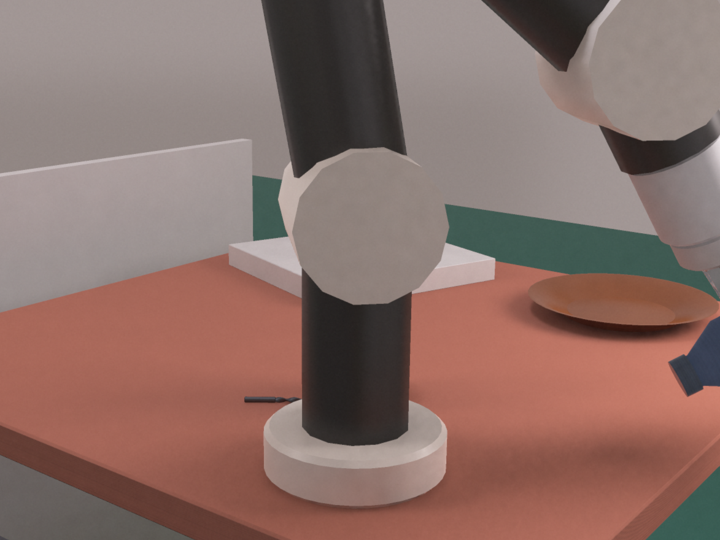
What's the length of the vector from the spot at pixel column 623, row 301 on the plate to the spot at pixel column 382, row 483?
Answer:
roughly 57 cm
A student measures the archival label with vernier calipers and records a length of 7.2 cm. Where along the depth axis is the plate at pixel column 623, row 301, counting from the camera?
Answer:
roughly 119.2 cm
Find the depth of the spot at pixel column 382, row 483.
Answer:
roughly 70.8 cm
